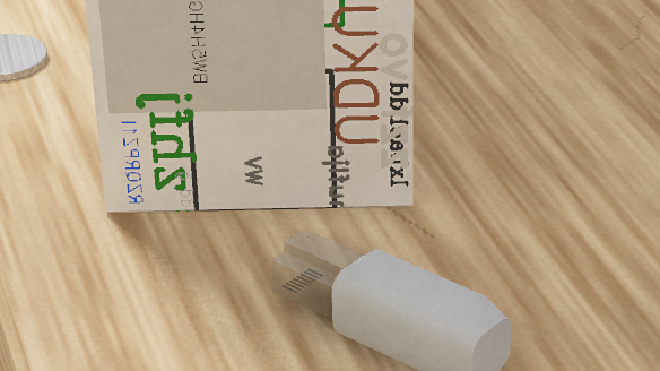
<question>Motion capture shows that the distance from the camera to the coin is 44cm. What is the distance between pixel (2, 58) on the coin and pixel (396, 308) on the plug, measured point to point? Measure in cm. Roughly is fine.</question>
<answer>14cm</answer>
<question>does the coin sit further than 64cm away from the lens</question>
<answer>no</answer>
